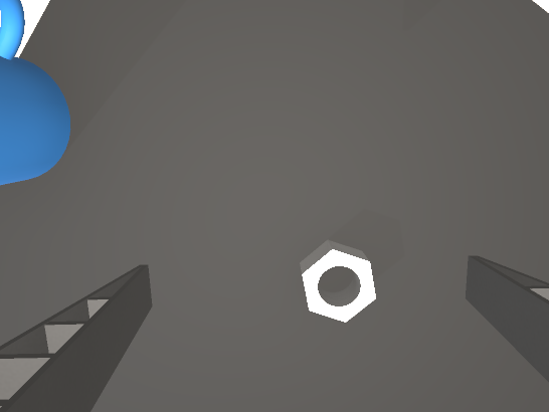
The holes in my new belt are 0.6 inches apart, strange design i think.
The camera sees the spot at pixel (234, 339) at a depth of 10.1 inches.
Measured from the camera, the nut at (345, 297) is 9.4 inches away.
